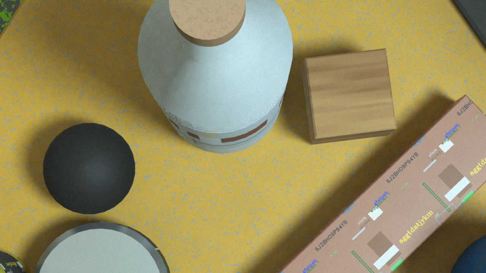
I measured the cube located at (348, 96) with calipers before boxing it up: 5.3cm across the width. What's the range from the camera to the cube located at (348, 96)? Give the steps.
Actual size = 5.3 cm (given)
Edge pixels: (305, 101), (391, 91)
Apparent size = sqrt((391 - 305)**2 + (101 - 91)**2) = 87 px
Focal length ~ 1180 px
Depth = focal length * actual size / apparent size = 1180 * 5.3 / 87 = 71.9 cm
